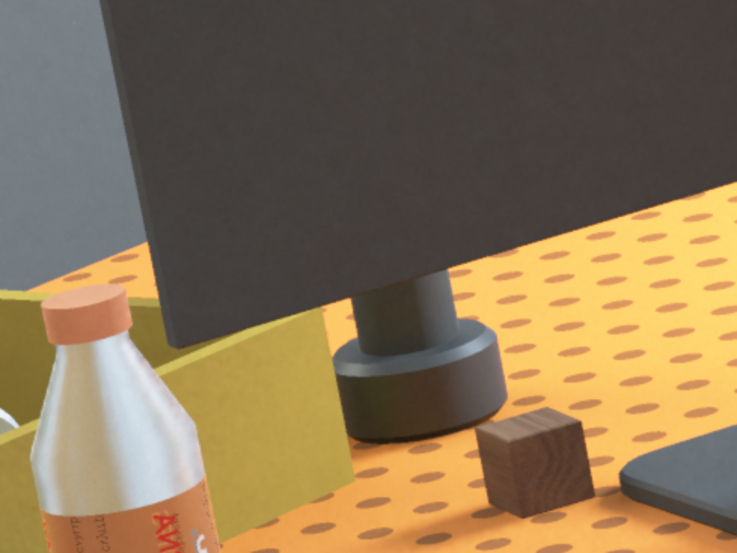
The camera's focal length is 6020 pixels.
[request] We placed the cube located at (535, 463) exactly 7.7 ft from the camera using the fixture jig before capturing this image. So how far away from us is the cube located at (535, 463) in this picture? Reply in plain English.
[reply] The depth is 7.7 ft.
